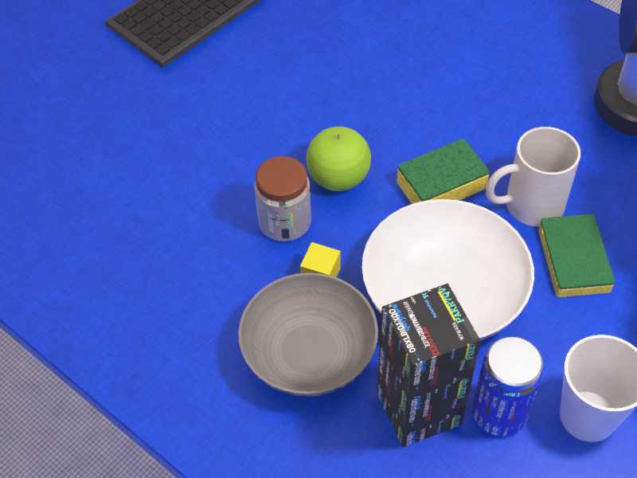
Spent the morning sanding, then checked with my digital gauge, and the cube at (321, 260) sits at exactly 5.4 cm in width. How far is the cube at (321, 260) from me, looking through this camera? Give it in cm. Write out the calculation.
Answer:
Real span ≈ 5.4 cm (given)
Endpoints: (304, 257), (340, 261)
Span in pixels = √((340 - 304)² + (261 - 257)²) = 36 px
Focal length ≈ 990 px
Depth = focal length × real span / span in pixels = 990 × 5.4 / 36 = 148.5 cm
